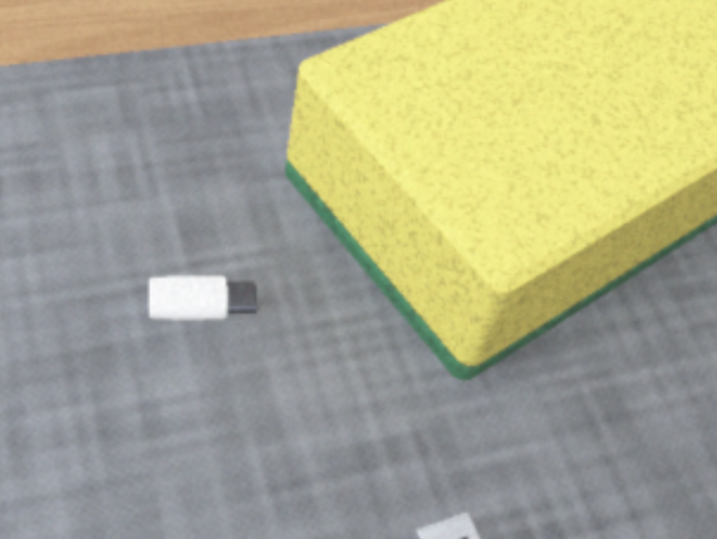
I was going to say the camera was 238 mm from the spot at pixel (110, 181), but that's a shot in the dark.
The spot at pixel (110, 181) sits 280 mm from the camera.
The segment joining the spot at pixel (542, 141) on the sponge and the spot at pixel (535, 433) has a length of 66 mm.
